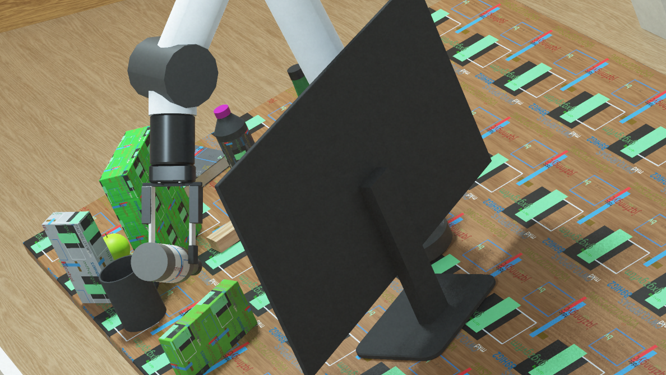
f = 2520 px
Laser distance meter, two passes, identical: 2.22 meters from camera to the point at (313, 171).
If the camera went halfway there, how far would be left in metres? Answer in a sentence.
That comes to 1.11 meters.
